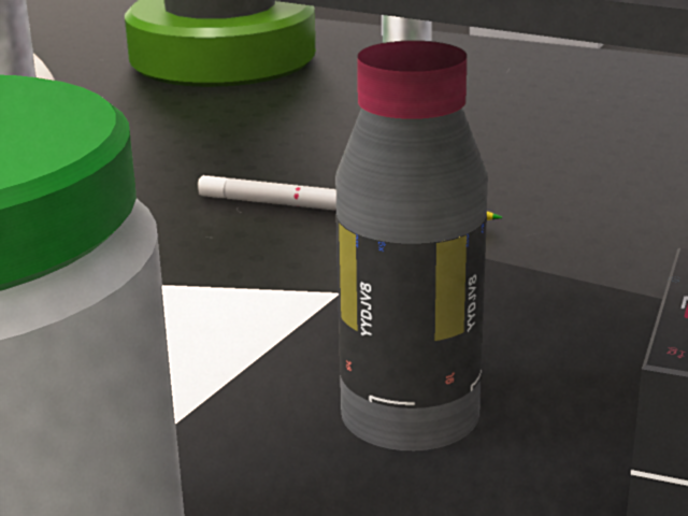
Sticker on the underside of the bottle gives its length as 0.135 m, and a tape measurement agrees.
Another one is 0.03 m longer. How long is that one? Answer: 0.165 m
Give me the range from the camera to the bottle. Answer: 0.372 m
